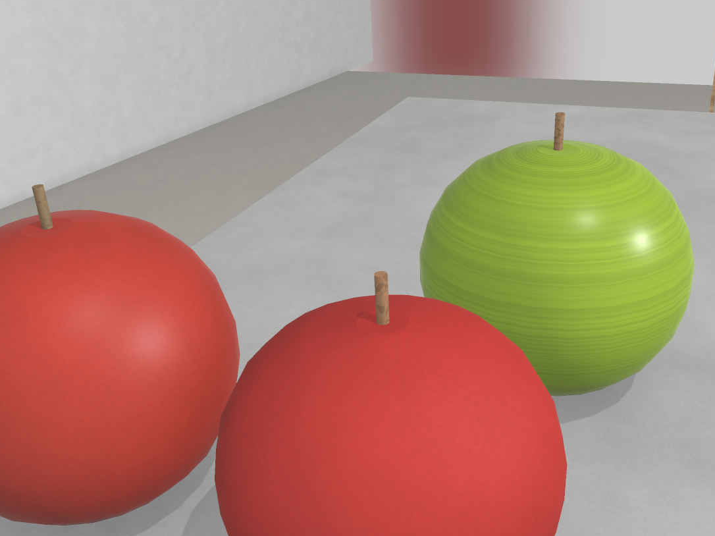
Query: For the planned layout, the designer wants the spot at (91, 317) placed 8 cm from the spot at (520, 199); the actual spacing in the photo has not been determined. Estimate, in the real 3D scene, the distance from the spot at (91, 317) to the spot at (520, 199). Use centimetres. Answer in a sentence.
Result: The distance from the spot at (91, 317) to the spot at (520, 199) is 11 cm.
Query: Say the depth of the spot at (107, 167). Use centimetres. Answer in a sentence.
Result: The camera is separated from the spot at (107, 167) by 336.2 cm.
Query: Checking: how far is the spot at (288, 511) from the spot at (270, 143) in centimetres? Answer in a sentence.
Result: The direct distance between the spot at (288, 511) and the spot at (270, 143) works out to 349.6 cm.
